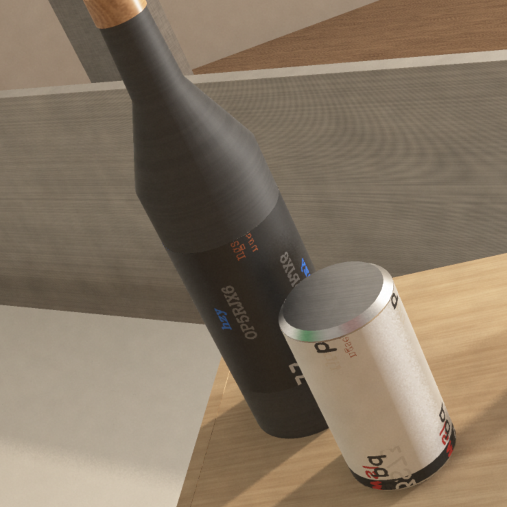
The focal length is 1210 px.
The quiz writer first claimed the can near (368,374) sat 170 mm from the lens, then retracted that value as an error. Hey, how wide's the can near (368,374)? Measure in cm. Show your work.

Depth ≈ 66.2 cm
Edges: (317, 402), (422, 351)
Apparent size = √((422 - 317)² + (402 - 351)²) = 117 px
Real size = depth · apparent size / focal length = 66.2 · 117 / 1210 = 6.4 cm
